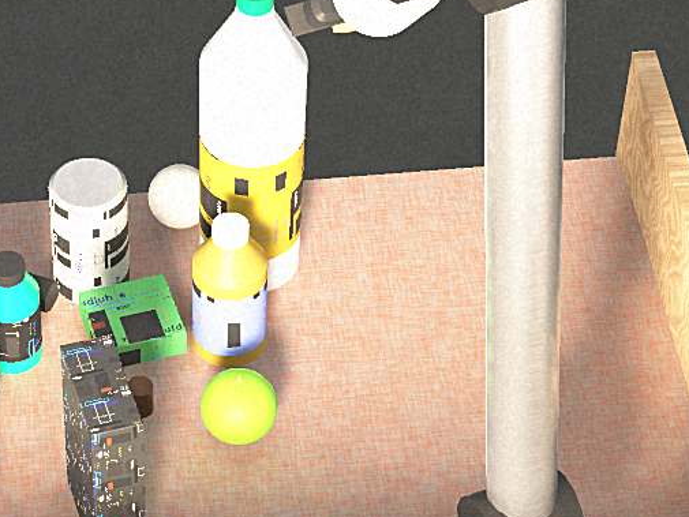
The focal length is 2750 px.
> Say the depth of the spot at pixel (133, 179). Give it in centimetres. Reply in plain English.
Estimated at 360 cm.
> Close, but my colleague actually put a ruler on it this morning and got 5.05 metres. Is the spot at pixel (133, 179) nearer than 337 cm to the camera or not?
nope
